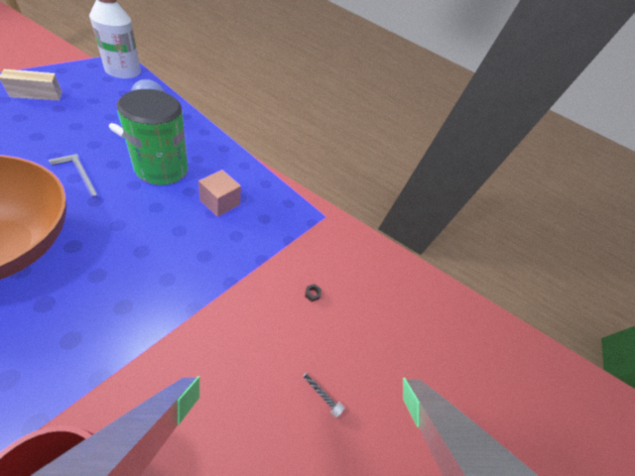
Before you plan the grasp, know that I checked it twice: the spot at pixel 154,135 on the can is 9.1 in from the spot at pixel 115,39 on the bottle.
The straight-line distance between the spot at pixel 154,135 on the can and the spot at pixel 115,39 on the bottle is 9.1 in.
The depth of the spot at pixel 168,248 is 12.2 in.
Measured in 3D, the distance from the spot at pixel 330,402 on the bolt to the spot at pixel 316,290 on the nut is 4.1 in.
